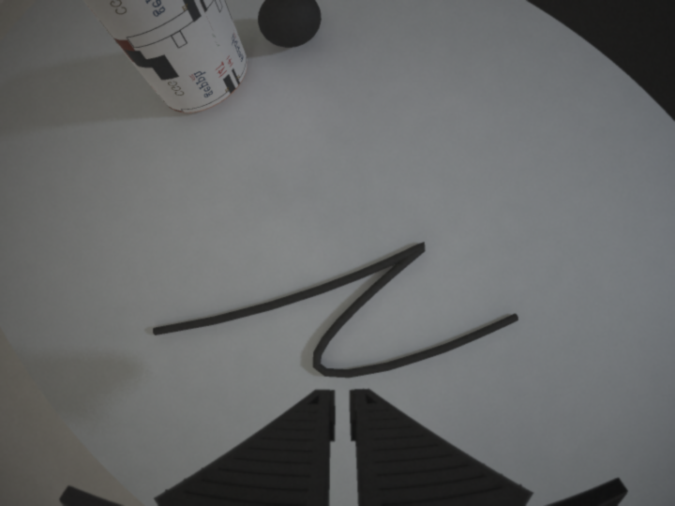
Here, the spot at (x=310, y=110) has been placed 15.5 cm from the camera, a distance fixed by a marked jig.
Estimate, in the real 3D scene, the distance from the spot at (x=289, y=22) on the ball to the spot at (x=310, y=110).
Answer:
~4.7 cm
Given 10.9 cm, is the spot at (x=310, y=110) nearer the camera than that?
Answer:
Nope
